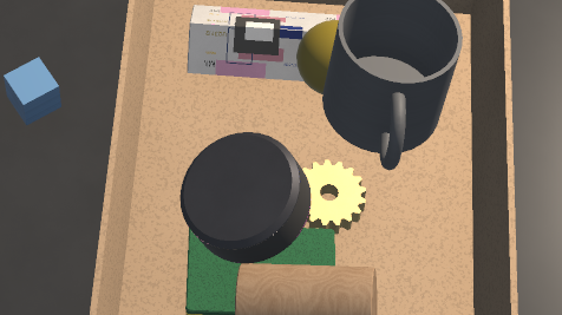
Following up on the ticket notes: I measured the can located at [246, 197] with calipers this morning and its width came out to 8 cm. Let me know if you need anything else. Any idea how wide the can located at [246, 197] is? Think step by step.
True size ≈ 8.0 cm (as stated)
Answer: 8.0 cm
